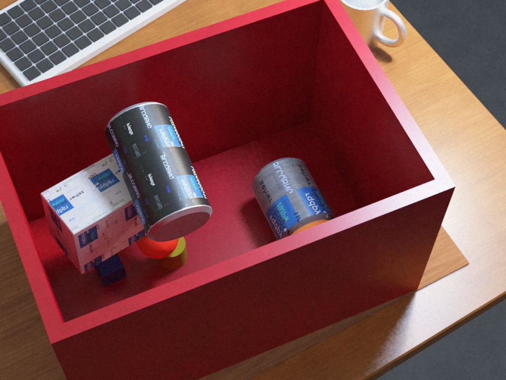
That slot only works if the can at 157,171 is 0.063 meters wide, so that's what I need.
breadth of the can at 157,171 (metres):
0.064
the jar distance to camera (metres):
1.045
